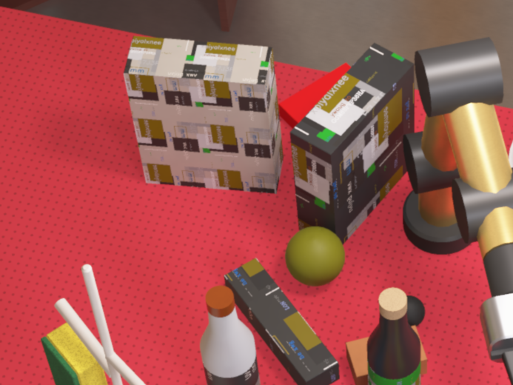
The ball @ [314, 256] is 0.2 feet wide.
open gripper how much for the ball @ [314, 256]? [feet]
0.2 feet.
